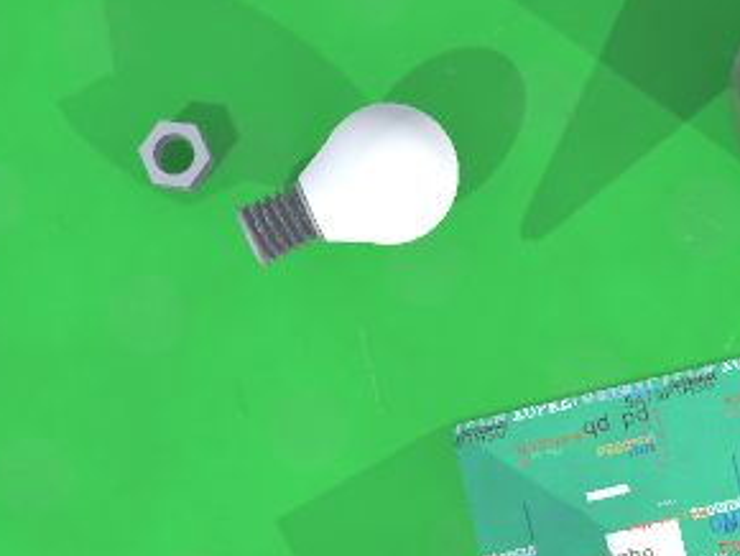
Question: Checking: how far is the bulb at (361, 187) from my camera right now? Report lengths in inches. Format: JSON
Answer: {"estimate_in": 9.8}

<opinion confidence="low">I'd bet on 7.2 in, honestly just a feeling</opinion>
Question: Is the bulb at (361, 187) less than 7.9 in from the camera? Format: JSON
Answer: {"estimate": false}

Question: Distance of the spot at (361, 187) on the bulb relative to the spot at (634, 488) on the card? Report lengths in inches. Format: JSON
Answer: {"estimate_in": 4.2}

